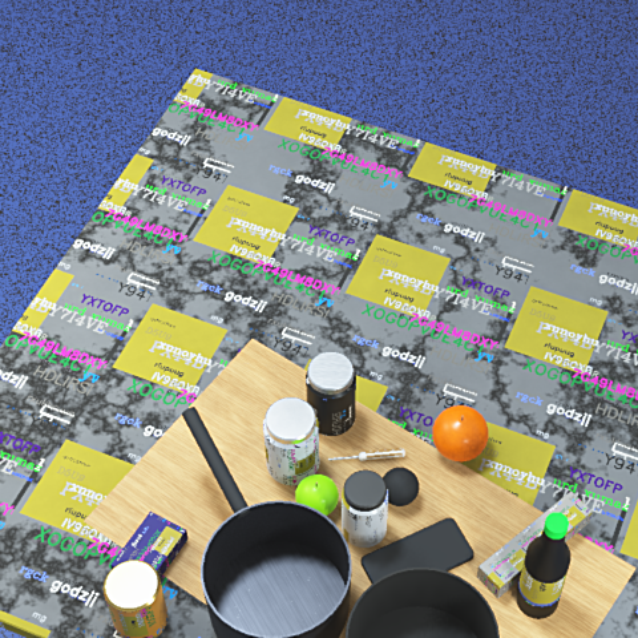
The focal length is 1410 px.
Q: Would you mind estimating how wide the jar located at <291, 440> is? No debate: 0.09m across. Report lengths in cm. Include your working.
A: True span = 9.0 cm (from the question)
So the width is 9.0 cm.
